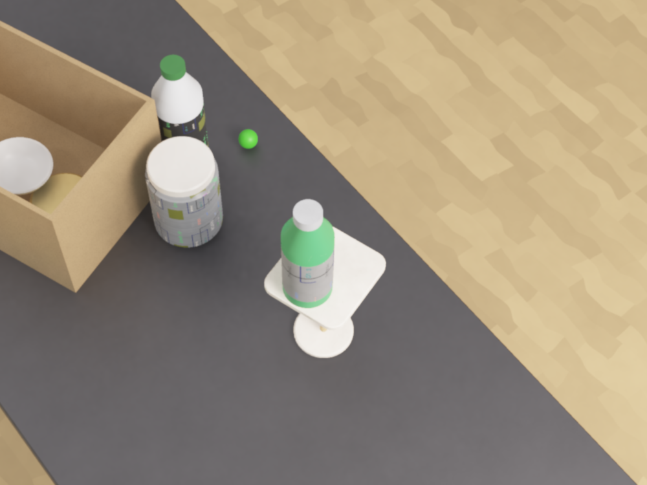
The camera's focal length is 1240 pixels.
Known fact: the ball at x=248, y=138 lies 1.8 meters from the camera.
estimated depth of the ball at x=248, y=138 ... 1.8 meters
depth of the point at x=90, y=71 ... 1.66 meters
